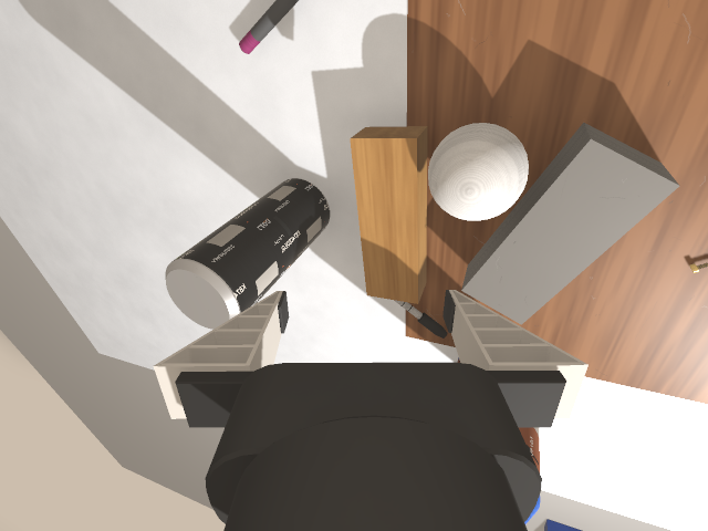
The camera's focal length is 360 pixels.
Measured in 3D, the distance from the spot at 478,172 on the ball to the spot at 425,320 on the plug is 6.5 inches.
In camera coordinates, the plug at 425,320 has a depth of 12.7 inches.
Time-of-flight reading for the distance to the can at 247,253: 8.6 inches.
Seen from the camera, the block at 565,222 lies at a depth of 8.1 inches.
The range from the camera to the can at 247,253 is 8.6 inches.
